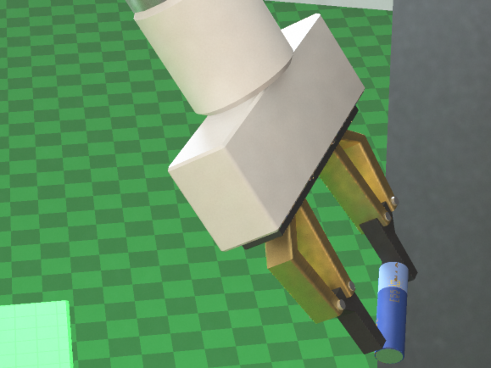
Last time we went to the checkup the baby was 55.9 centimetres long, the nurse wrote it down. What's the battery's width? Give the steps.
Distance from the camera ~ 77.6 cm
Edge pixels: (376, 311), (405, 313)
Span in the image = sqrt((405 - 376)**2 + (313 - 311)**2) = 29 px
Focal length ~ 1630 px
Real span = distance from the camera * span in the image / focal length = 77.6 * 29 / 1630 = 1.4 cm
